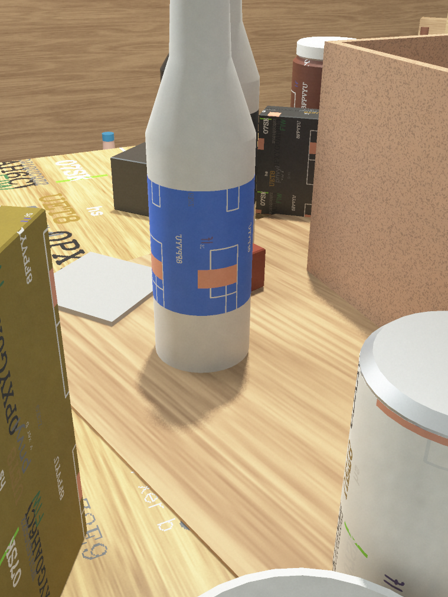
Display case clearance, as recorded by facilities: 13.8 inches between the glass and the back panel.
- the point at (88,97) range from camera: 109.8 inches
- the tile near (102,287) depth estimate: 19.1 inches
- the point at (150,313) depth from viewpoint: 18.1 inches
